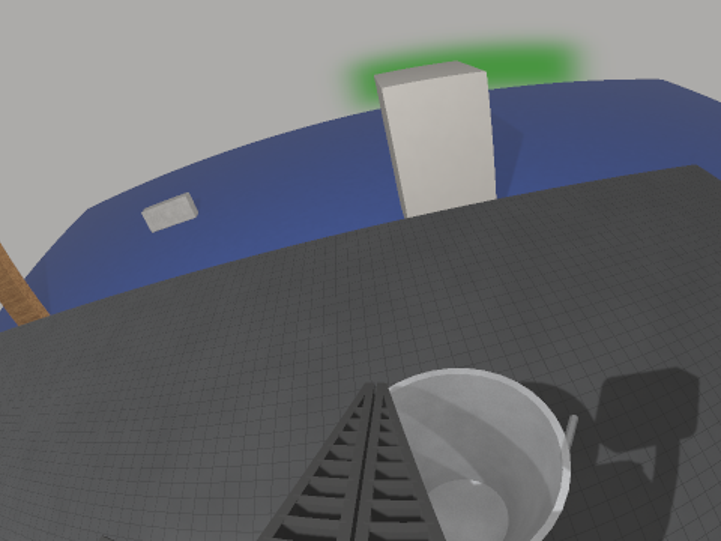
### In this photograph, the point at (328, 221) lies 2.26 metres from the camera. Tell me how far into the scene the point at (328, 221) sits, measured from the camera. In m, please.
2.26 metres

